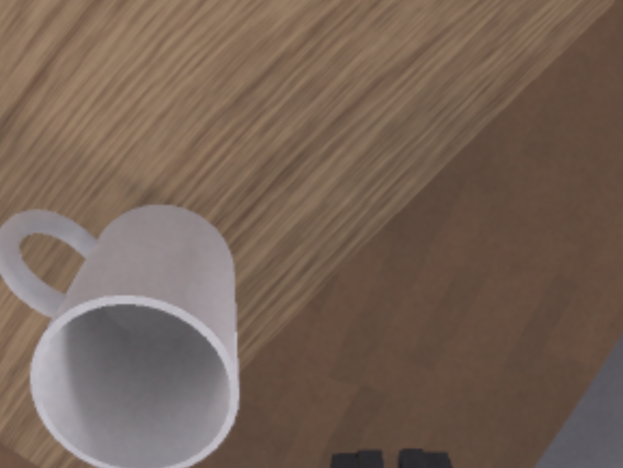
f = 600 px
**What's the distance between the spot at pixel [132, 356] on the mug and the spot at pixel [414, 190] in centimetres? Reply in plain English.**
The vector from the spot at pixel [132, 356] on the mug to the spot at pixel [414, 190] has a length of 16.1 centimetres.

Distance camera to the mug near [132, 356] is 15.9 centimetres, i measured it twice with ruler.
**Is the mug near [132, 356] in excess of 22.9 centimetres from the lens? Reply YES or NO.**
NO

